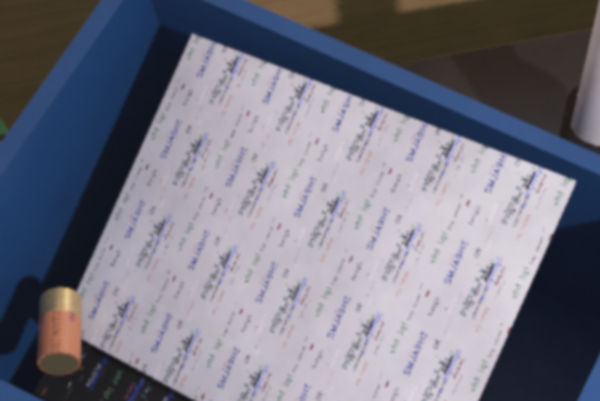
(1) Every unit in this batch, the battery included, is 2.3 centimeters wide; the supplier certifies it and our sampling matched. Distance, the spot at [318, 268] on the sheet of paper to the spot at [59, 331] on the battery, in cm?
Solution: 16.3
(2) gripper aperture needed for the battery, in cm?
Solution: 2.3
